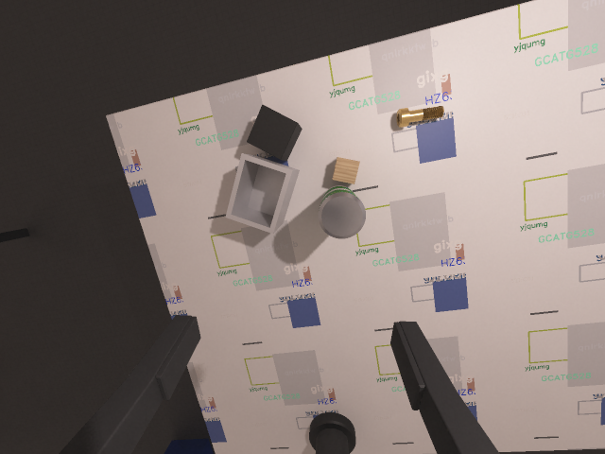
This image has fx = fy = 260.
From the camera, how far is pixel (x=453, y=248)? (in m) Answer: 0.409 metres
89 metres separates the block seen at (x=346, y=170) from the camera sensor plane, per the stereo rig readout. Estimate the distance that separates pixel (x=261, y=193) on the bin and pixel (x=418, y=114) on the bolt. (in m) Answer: 0.257 metres
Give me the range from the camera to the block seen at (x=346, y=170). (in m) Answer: 89 metres can't be right. It looks like about 0.37 metres.
